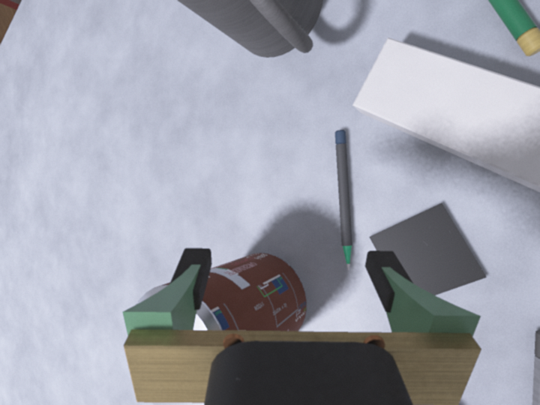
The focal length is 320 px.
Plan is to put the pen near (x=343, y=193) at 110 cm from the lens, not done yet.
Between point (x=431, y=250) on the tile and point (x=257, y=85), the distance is 18 cm.
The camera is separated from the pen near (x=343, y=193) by 23 cm.
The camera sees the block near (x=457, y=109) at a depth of 18 cm.
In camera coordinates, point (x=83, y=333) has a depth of 39 cm.
